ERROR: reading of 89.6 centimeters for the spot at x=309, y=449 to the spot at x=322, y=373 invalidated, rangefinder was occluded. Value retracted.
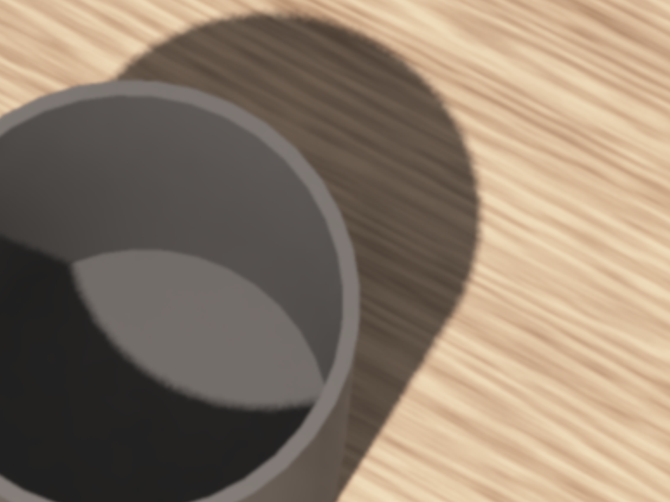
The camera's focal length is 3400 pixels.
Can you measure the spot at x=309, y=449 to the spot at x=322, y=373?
It comes to 9.7 centimeters.

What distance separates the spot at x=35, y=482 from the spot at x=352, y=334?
Close to 11.8 centimeters.

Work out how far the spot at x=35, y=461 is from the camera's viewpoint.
70.9 centimeters.

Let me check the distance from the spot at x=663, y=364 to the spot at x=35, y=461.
Looks like 13.4 centimeters.

